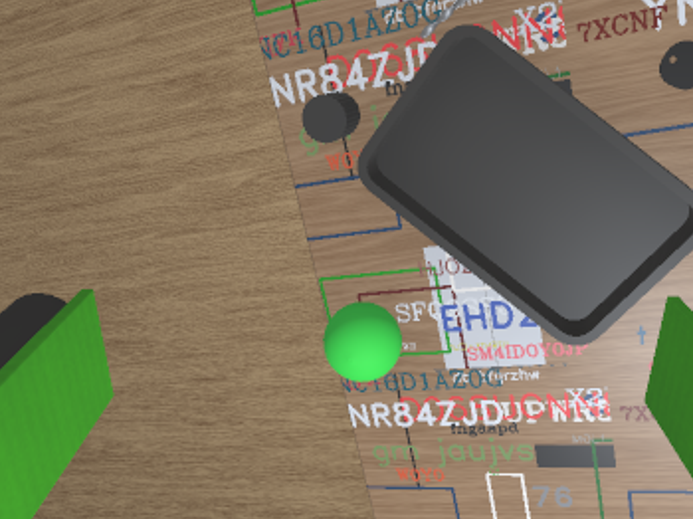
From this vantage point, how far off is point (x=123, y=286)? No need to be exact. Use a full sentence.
Measured from the camera, point (x=123, y=286) is 140 cm away.
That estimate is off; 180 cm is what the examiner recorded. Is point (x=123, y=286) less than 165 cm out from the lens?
No
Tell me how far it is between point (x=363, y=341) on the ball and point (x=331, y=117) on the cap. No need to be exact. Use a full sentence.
Between point (x=363, y=341) on the ball and point (x=331, y=117) on the cap, the distance is 19 cm.
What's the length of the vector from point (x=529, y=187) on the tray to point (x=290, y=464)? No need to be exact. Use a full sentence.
The distance from point (x=529, y=187) on the tray to point (x=290, y=464) is 154 cm.
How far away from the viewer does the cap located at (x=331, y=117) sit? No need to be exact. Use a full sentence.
The distance between the lens and the cap located at (x=331, y=117) is 49 cm.
